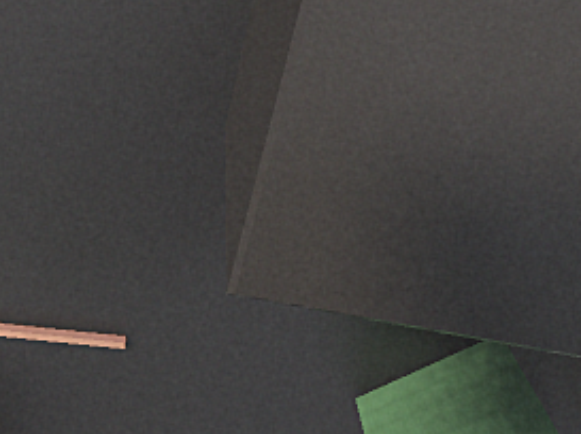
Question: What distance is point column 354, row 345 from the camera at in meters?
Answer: Estimated at 0.155 metres.

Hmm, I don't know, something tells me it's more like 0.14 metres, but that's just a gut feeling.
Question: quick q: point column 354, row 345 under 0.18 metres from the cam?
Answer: yes

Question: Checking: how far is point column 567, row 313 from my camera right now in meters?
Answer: Somewhere near 0.082 metres.

